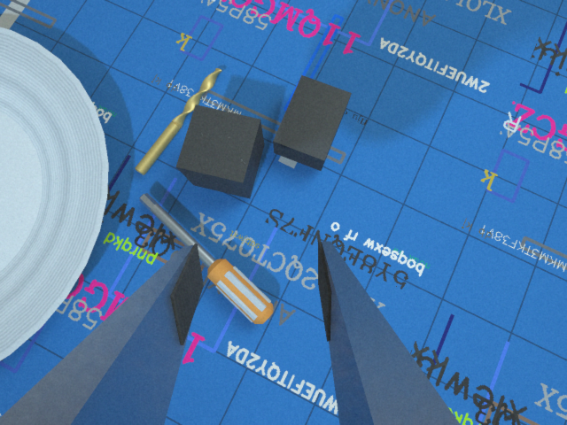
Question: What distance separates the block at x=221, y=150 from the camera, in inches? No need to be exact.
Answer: 7

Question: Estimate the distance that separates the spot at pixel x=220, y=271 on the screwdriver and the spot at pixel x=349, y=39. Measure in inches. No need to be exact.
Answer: 7

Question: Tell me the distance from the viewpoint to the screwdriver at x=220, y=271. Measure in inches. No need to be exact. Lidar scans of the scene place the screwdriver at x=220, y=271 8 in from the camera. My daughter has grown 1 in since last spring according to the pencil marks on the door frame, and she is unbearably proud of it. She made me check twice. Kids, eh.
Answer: 8

